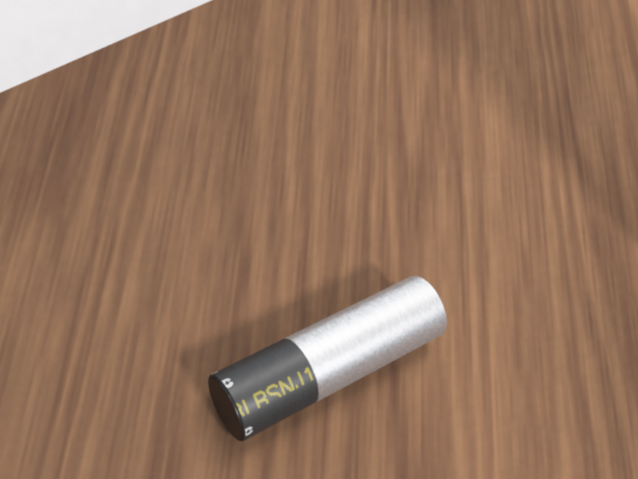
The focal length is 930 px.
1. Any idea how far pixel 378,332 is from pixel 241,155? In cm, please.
6 centimetres or so.
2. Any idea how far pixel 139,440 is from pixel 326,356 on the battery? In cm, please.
Around 4 centimetres, point to point.
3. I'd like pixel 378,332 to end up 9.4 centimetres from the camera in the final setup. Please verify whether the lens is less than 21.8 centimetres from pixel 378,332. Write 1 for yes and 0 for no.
1
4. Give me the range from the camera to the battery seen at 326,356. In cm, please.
The camera is 18.3 centimetres from the battery seen at 326,356.
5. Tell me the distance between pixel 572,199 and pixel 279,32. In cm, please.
Roughly 8.8 centimetres in a straight line.
